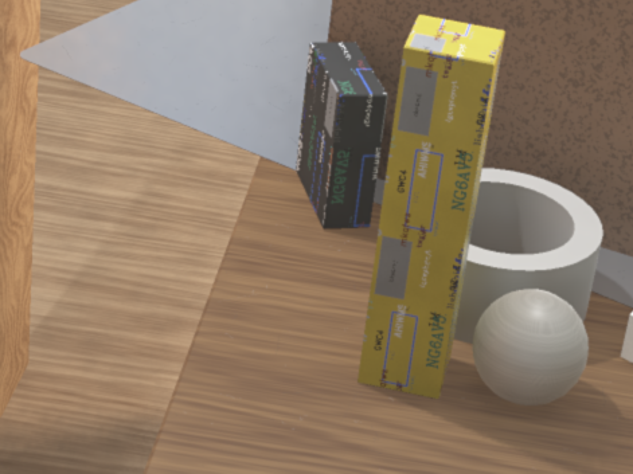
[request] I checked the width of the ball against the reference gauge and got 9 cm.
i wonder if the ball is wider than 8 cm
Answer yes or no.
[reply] Yes.
